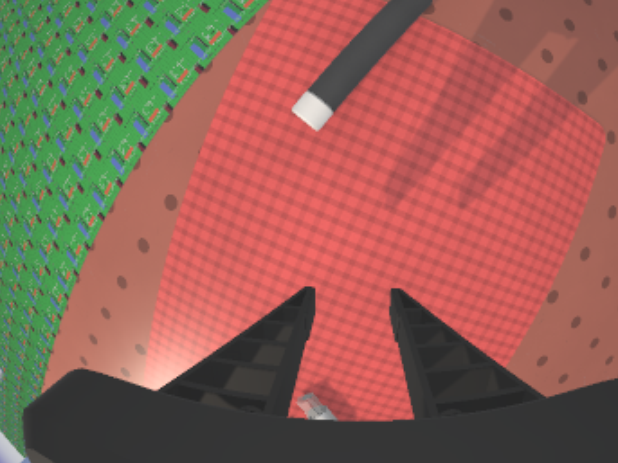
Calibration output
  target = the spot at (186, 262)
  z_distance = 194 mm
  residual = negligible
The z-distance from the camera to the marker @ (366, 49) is 139 mm.
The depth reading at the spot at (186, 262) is 194 mm.
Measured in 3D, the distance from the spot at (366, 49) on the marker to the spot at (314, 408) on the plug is 217 mm.
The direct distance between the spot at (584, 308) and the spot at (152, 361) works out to 324 mm.
